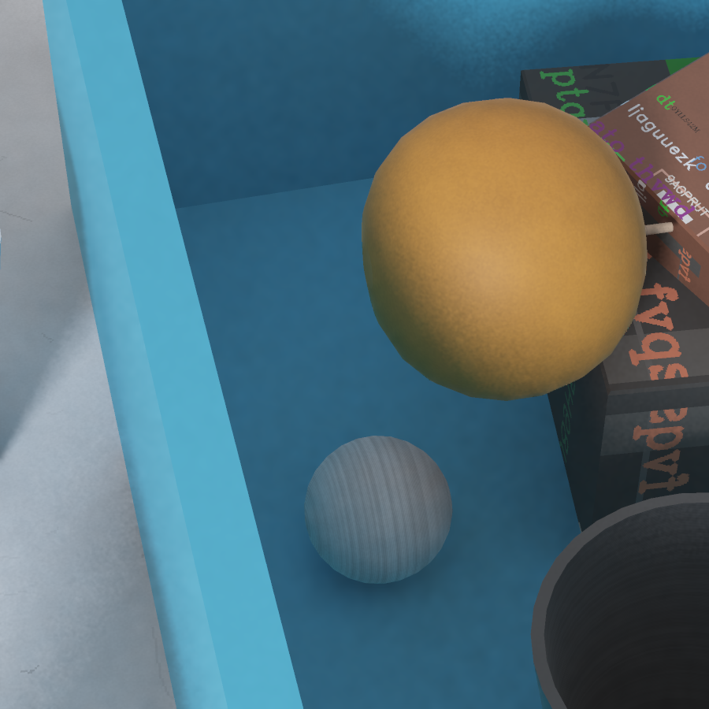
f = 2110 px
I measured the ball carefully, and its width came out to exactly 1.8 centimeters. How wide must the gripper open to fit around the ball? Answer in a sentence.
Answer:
I'll go with the given 1.8 centimeters.
